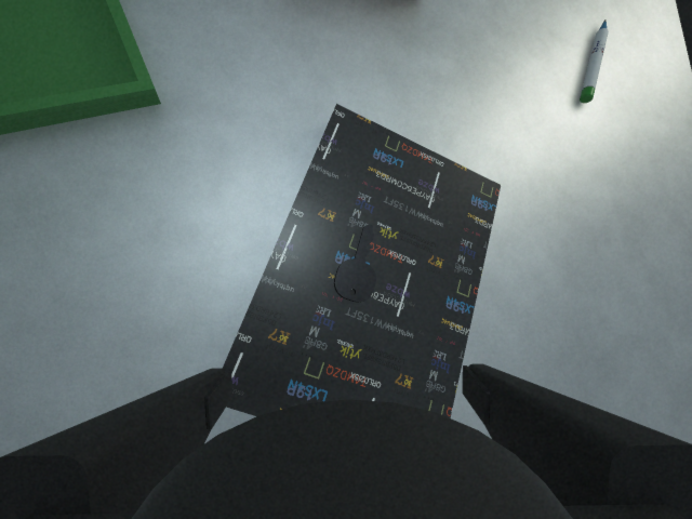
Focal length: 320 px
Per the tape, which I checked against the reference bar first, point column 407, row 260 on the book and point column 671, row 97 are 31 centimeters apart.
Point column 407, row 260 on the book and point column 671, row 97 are 31 centimeters apart.
